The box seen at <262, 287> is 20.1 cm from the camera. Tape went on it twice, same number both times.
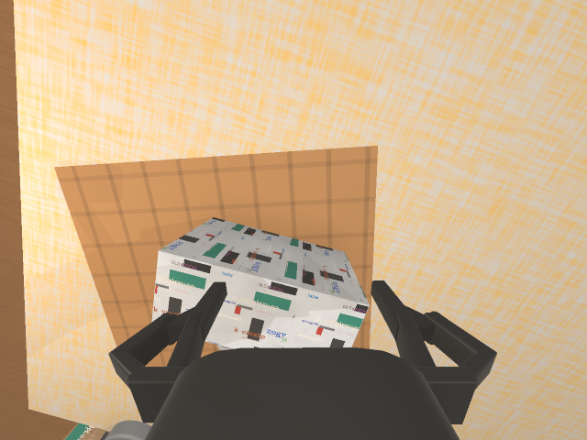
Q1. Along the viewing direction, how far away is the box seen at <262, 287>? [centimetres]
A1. 20.1 cm

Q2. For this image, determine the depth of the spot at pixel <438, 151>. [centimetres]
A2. 28.1 cm

